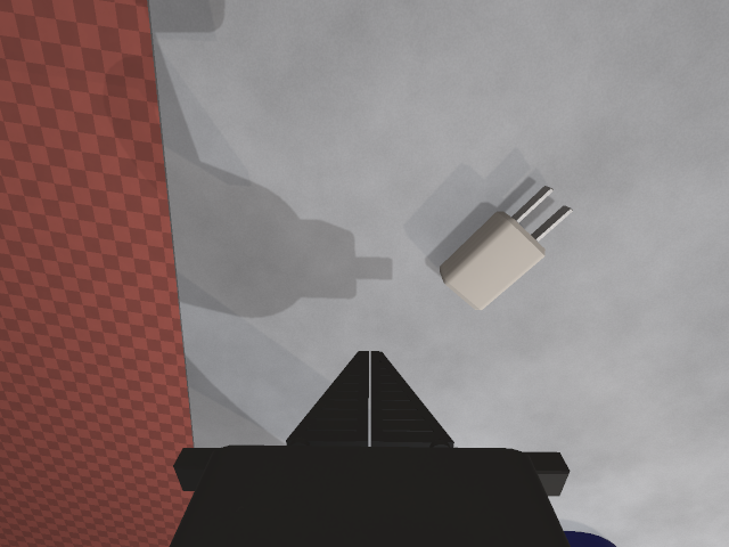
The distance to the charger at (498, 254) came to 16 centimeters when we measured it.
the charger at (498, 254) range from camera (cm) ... 16
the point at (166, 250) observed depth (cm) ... 94.9
